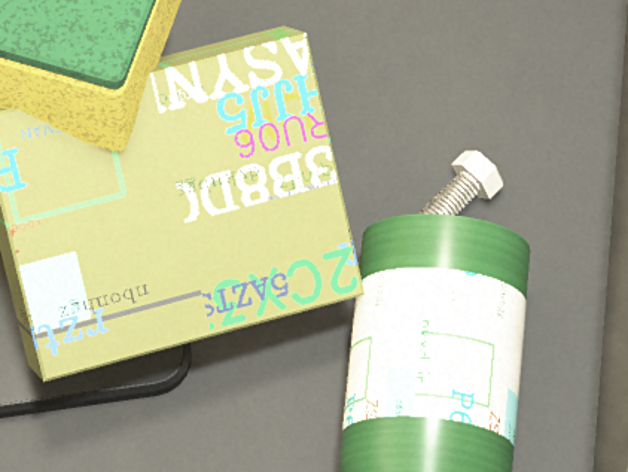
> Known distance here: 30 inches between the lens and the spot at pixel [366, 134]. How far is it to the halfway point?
15 inches
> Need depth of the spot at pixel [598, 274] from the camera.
29.6 inches
